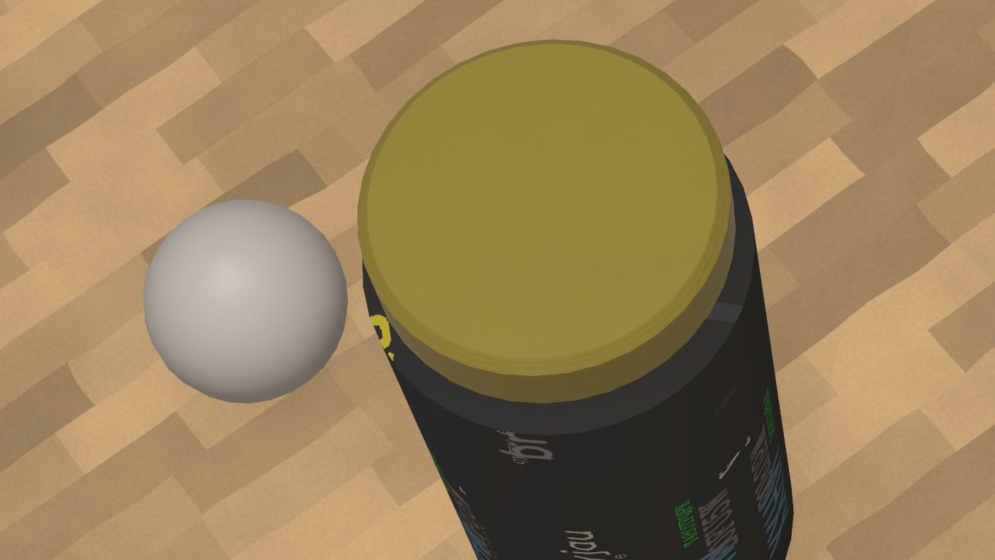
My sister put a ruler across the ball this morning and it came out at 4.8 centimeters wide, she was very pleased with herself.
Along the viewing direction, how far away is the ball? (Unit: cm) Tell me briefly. 65.7cm from the camera.
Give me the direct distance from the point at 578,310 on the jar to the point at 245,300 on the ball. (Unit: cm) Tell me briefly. 16.7cm
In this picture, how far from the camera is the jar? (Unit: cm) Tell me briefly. 50.6cm.
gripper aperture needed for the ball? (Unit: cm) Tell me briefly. 4.8cm
